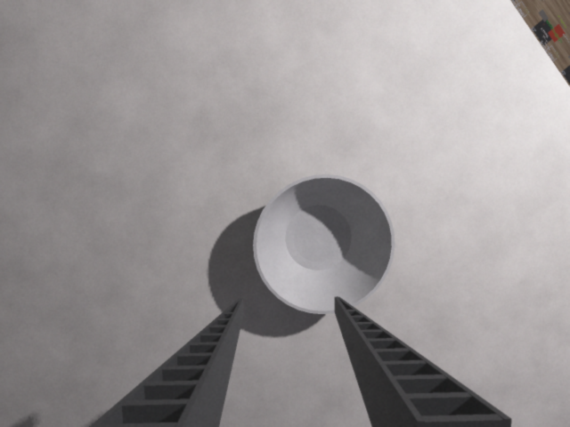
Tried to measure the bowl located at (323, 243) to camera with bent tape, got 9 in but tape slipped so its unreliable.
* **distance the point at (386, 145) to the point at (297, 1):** 6 in.
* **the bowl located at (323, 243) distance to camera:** 12 in.
